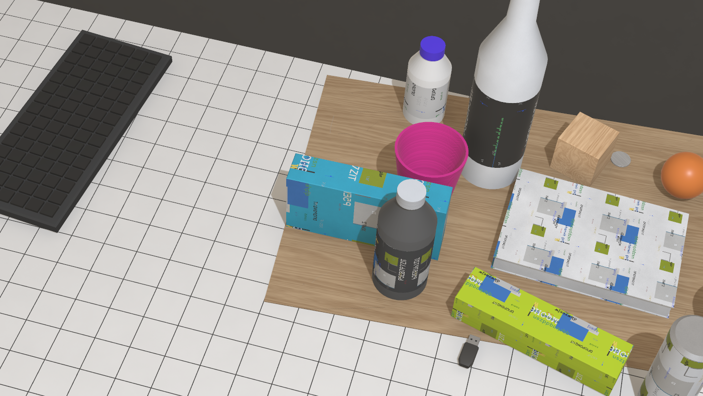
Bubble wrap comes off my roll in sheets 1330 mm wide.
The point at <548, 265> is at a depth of 1233 mm.
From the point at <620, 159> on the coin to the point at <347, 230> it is 366 mm.
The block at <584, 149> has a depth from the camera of 1302 mm.
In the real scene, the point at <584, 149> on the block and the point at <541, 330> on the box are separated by 255 mm, point to point.
